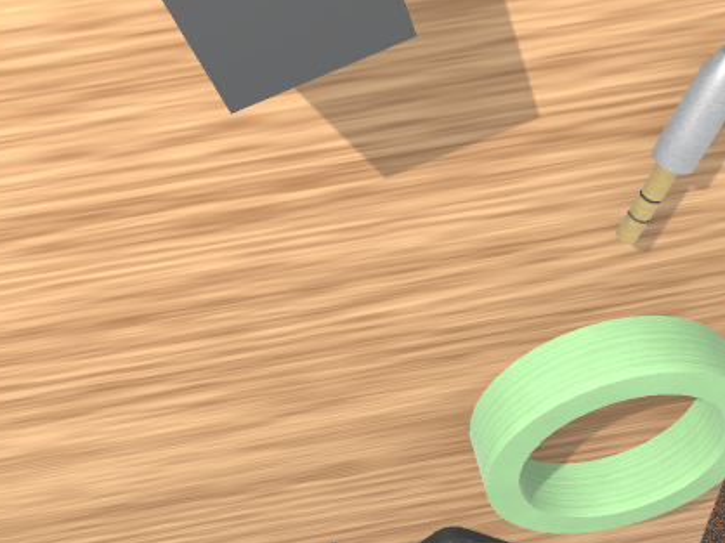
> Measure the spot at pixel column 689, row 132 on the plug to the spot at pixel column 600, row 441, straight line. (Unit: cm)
I get 16cm.
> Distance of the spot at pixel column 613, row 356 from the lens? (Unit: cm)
Close to 32cm.
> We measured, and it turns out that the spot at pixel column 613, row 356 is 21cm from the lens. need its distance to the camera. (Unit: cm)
The depth is 21cm.
